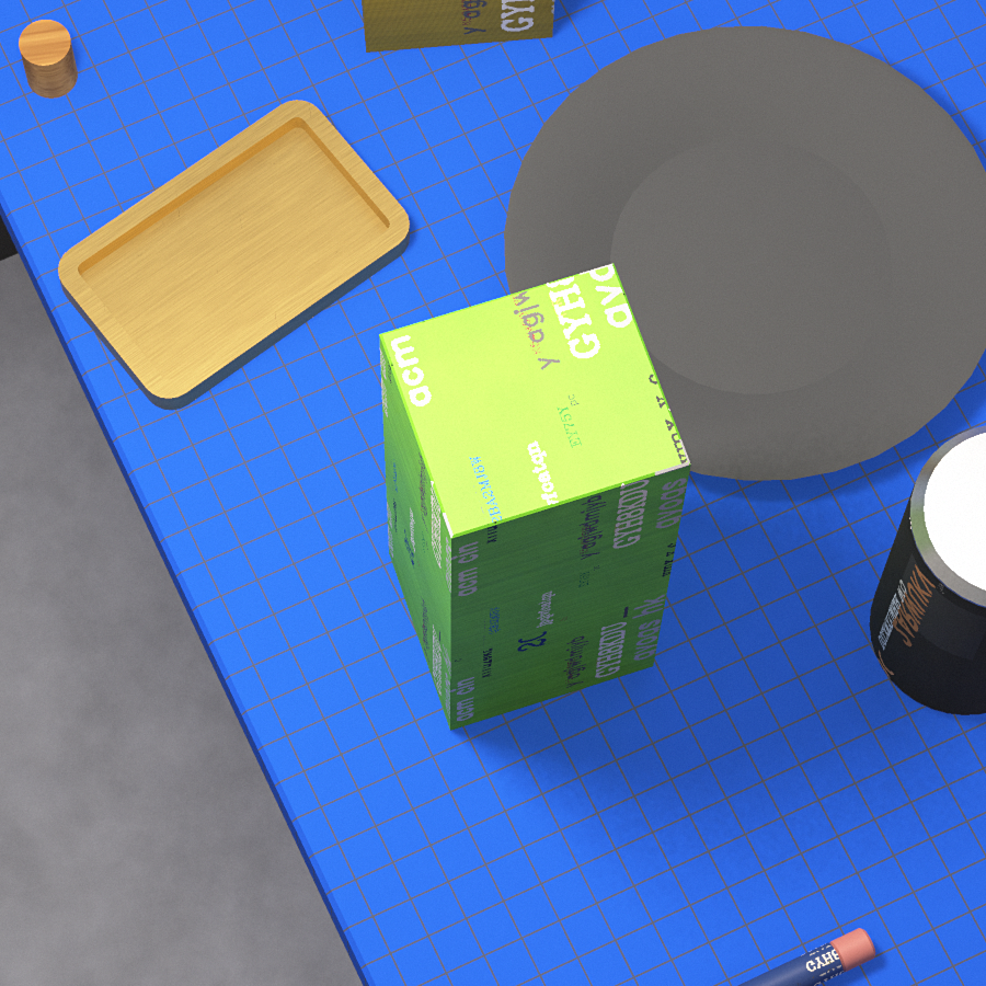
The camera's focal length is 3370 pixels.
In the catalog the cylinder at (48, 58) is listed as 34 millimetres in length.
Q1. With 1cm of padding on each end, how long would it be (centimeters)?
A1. 5.4

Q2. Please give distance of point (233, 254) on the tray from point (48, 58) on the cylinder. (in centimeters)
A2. 11.4

